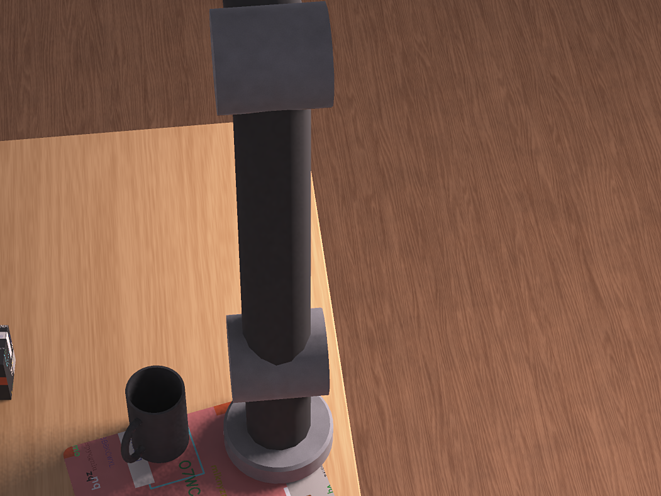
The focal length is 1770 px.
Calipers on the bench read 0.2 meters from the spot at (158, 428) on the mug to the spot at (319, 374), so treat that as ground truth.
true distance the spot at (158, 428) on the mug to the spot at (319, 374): 0.2 meters
